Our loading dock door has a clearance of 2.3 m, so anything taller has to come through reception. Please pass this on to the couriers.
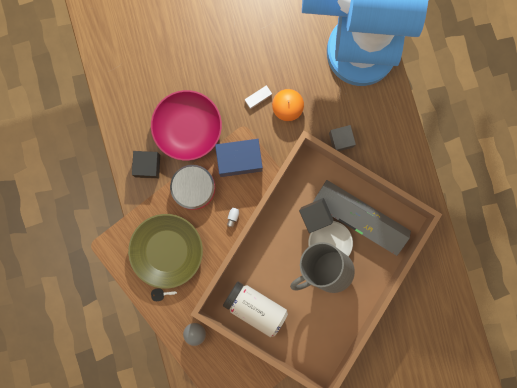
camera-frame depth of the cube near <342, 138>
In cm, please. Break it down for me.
Real size ≈ 4.3 cm
Edges: (331, 141), (353, 135)
Size in pixels = √((353 - 331)² + (141 - 135)²) = 23 px
Focal length ≈ 780 px
Distance = focal length × real size / size in pixels = 780 × 4.3 / 23 = 145.8 cm
